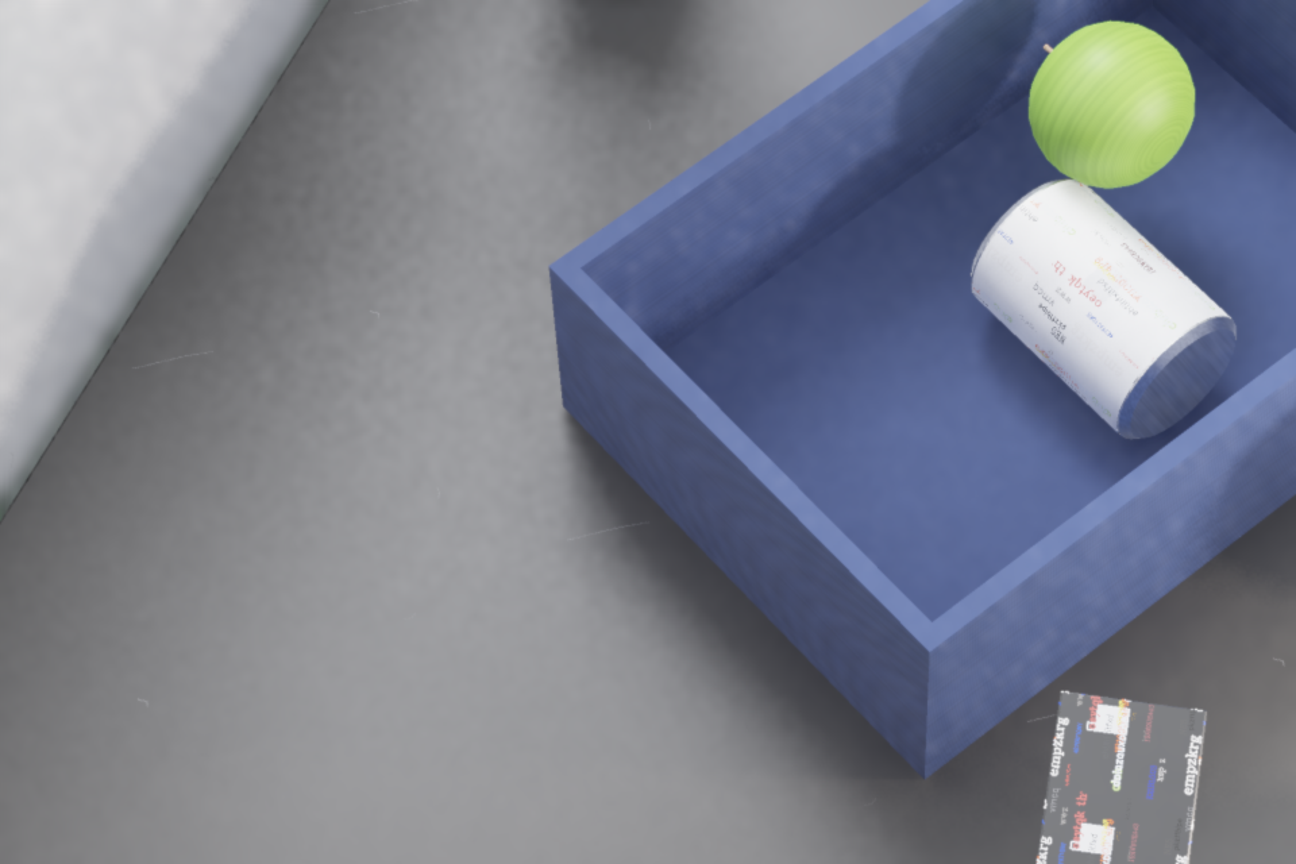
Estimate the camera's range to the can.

6.5 ft.

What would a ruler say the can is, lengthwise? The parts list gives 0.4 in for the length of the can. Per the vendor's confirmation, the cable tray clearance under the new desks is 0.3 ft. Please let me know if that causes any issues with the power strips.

0.4 in can't be right. It looks like about 0.4 ft.

